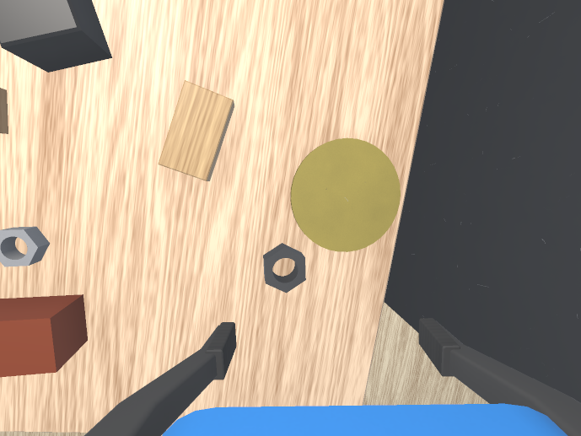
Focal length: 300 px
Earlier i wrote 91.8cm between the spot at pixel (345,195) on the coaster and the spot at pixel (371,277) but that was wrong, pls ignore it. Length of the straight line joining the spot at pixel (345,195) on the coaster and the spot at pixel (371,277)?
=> 7.8cm
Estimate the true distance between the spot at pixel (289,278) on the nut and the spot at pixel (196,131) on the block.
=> 13.1cm
